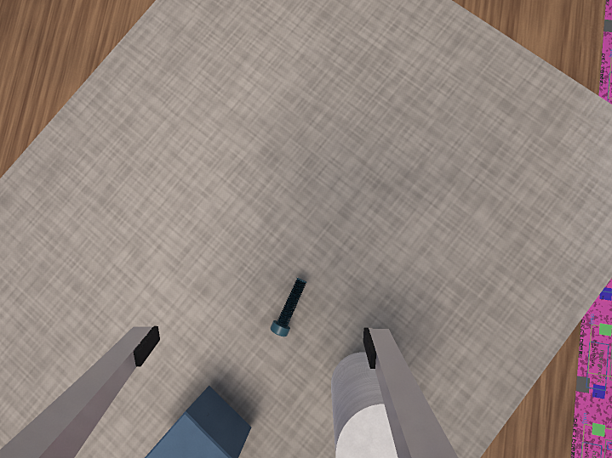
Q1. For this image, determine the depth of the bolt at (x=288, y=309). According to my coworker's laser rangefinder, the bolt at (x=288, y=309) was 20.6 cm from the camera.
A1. 20.6 cm.

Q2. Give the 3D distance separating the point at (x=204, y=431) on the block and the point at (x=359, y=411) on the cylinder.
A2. 9.3 cm.

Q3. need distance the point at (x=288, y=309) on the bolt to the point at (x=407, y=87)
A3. 17.6 cm.

